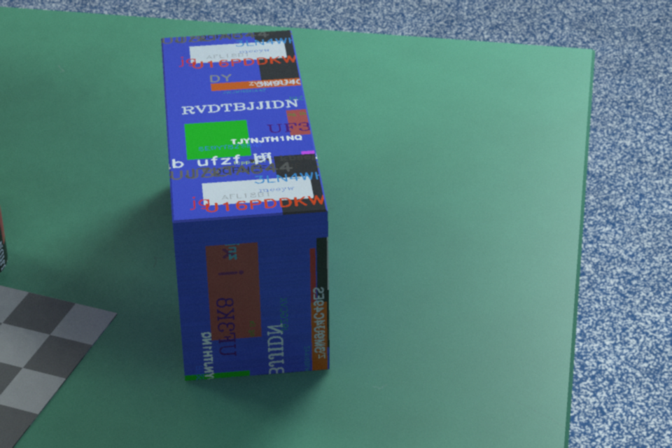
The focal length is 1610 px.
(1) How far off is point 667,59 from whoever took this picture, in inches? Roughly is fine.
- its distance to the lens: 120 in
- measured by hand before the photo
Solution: 120
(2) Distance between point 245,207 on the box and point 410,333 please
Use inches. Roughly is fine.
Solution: 6
